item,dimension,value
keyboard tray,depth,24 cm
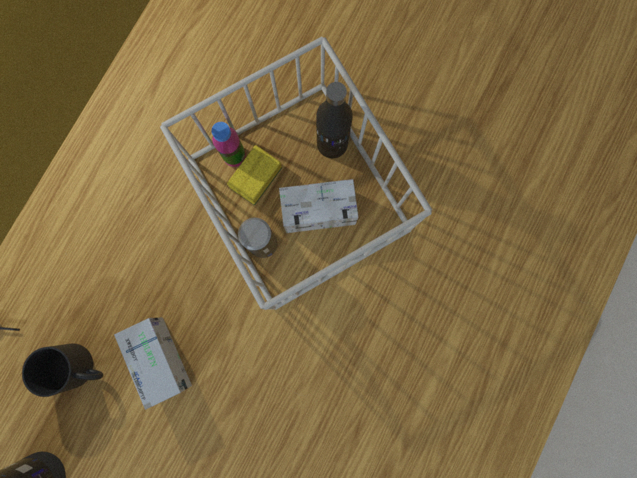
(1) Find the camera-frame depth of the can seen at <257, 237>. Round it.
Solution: About 80 cm
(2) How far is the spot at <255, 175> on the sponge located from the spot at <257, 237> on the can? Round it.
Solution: About 16 cm
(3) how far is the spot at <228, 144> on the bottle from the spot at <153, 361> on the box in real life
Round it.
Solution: About 38 cm
